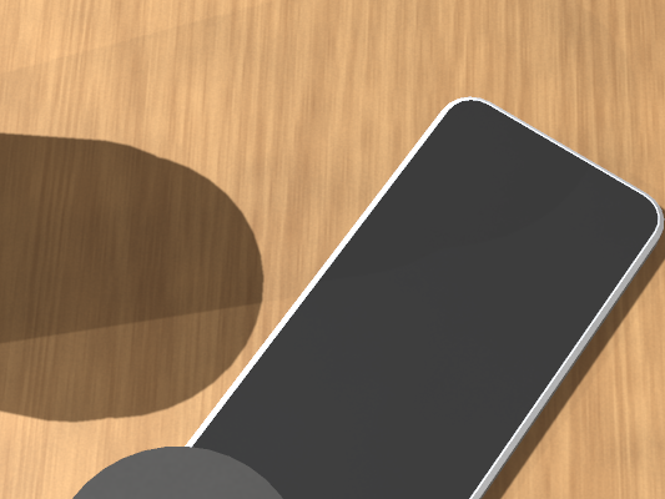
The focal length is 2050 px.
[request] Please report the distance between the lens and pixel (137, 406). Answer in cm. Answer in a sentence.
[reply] The z-distance from the camera to pixel (137, 406) is 56.7 cm.
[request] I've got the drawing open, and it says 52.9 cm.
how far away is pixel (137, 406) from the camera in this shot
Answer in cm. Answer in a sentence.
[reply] Pixel (137, 406) is at a depth of 52.9 cm.
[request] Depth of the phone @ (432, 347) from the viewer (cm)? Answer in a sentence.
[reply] The depth of the phone @ (432, 347) is 53 cm.
